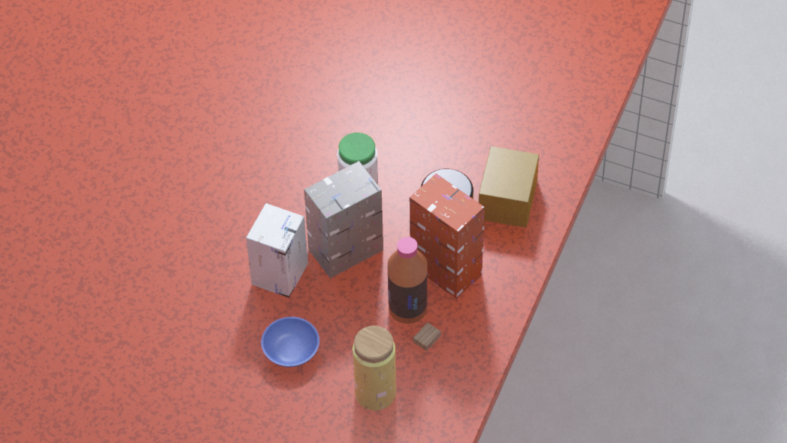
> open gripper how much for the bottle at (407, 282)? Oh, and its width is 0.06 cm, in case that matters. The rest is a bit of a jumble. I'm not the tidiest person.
About 0.06 m, going by the photo. Is 0.06 cm a typo?
